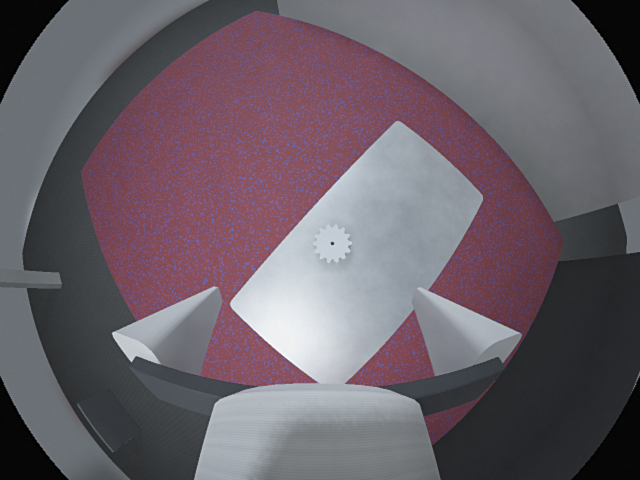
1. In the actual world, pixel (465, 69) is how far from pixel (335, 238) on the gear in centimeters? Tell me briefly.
That's roughly 50.5 centimeters.
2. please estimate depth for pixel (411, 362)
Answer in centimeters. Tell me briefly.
Its depth is about 27.5 centimeters.
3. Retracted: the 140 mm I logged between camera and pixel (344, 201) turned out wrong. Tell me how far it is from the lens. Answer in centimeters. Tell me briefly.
It's 30.8 centimeters away.
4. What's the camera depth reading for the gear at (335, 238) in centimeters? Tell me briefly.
The depth is 28.3 centimeters.
